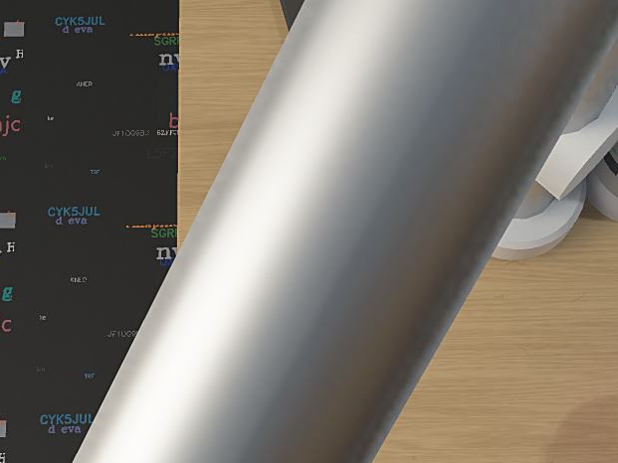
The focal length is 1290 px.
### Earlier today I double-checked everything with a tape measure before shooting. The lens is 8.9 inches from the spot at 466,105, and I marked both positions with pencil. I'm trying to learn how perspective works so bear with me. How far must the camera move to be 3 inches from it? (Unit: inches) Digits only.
5.9

